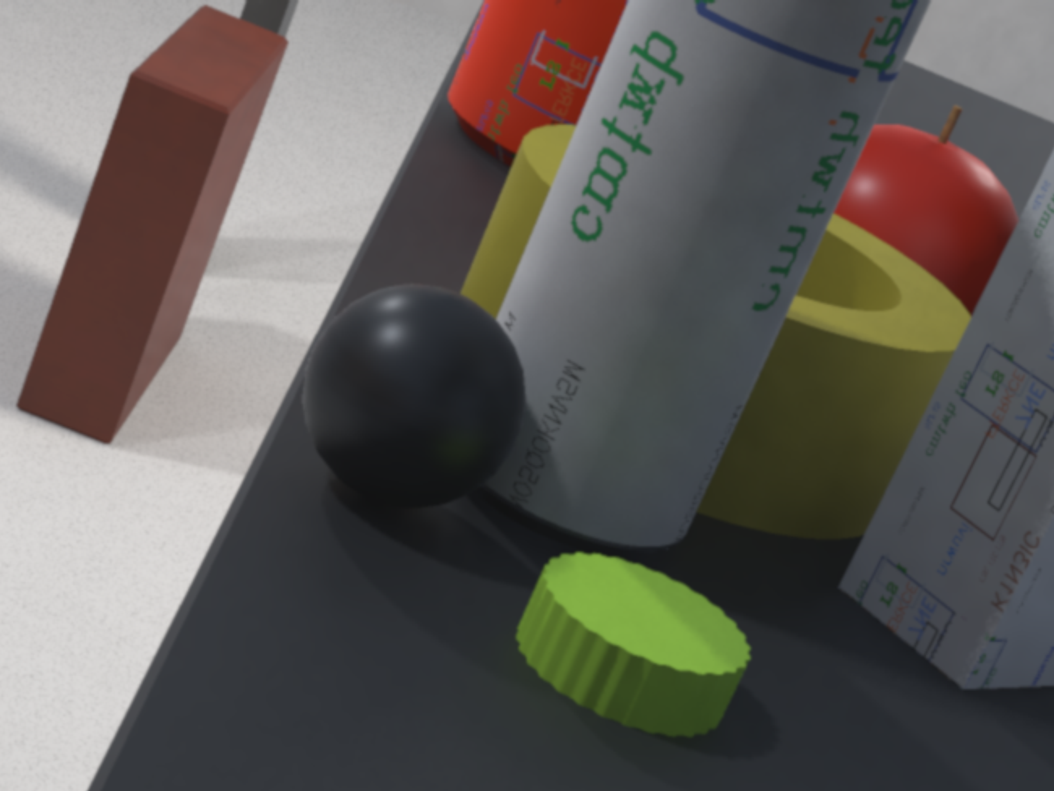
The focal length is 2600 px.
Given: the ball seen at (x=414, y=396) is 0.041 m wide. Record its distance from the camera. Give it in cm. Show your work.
Physical size = 4.1 cm (from the question)
Edge pixels: (311, 437), (516, 355)
Apparent size = √((516 - 311)² + (437 - 355)²) = 221 px
Distance = focal length × physical size / apparent size = 2600 × 4.1 / 221 = 48.2 cm
